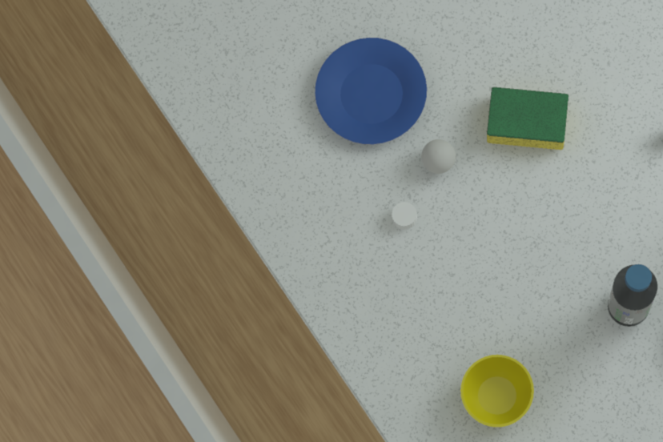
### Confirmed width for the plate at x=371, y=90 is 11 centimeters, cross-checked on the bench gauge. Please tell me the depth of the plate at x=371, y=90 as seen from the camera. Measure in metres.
1.89 meters

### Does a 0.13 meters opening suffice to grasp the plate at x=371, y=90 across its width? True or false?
true

